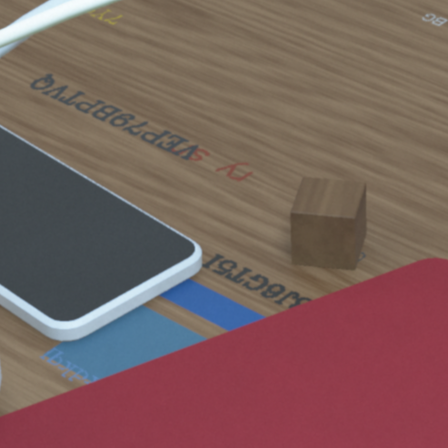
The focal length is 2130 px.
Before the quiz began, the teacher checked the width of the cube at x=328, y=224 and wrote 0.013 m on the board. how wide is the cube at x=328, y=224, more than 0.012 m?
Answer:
Yes.
